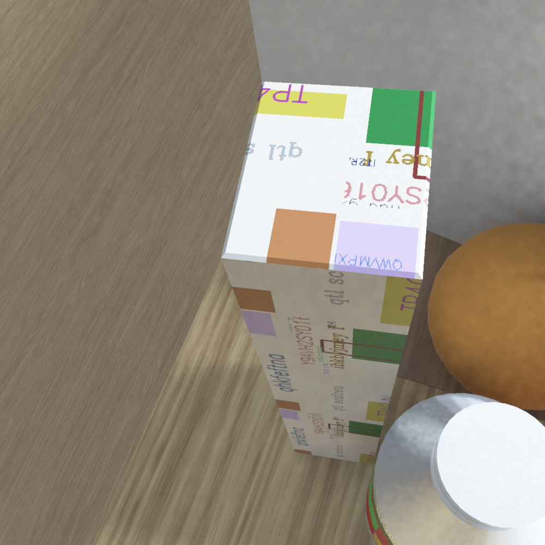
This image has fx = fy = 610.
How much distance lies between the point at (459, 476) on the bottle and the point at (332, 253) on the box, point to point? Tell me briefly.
About 7.7 centimetres.
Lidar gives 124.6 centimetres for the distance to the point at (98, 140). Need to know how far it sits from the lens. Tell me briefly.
According to the information above, 124.6 centimetres.
